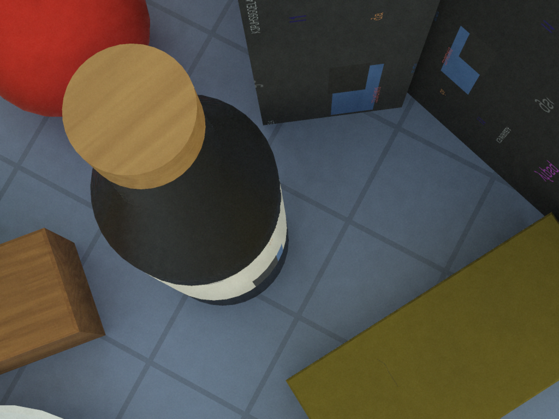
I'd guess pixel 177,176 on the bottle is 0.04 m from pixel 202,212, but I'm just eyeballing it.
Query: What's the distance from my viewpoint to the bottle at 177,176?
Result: About 0.225 m.
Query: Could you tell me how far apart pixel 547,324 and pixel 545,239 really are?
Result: About 0.035 m.
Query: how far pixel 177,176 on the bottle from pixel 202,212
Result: About 0.042 m.
